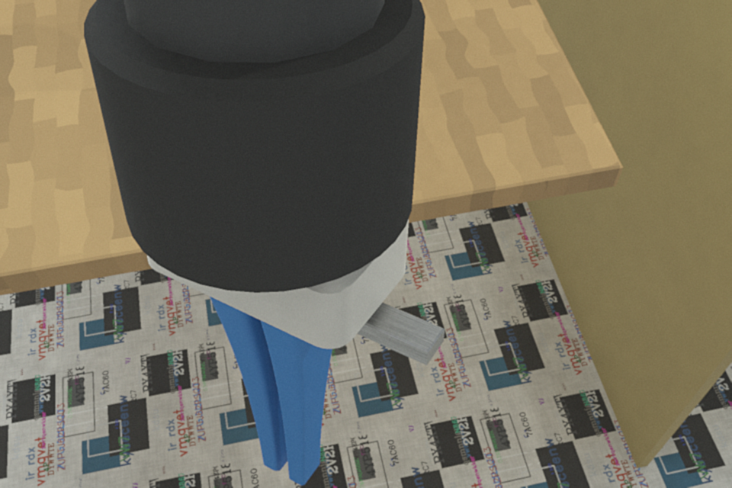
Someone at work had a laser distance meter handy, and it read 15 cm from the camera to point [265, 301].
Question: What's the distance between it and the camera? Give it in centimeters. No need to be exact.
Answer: 15 cm from the camera.

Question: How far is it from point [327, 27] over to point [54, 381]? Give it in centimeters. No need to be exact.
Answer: I get 113 cm.

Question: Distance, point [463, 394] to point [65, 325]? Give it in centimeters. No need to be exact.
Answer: It comes to 58 cm.

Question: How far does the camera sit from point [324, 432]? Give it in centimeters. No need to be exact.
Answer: It's 110 cm away.

